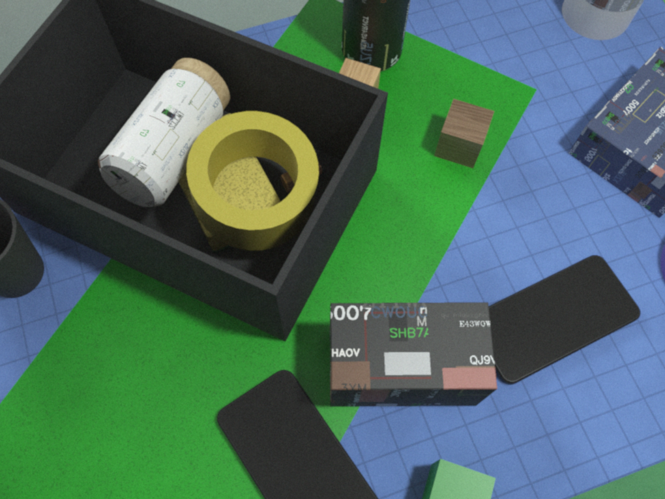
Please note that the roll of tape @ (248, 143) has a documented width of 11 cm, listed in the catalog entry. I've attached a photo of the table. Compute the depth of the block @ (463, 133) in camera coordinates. That's 60.6 cm.
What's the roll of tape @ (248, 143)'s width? It's 11 cm, as stated.
